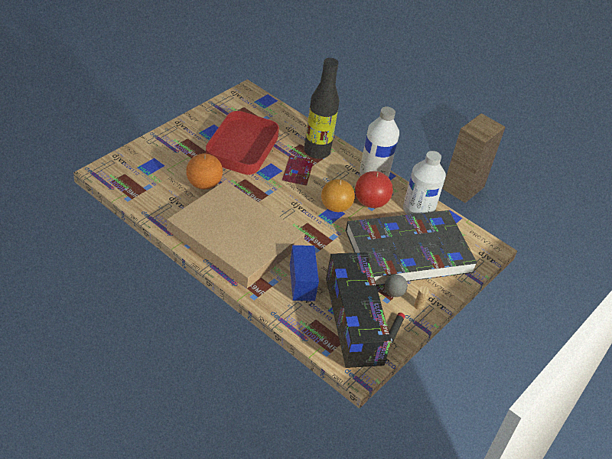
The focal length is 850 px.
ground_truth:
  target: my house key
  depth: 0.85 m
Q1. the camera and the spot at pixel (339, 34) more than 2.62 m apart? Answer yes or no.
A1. yes

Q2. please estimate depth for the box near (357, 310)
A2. 1.47 m

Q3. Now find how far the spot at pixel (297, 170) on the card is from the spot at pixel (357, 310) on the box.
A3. 0.45 m

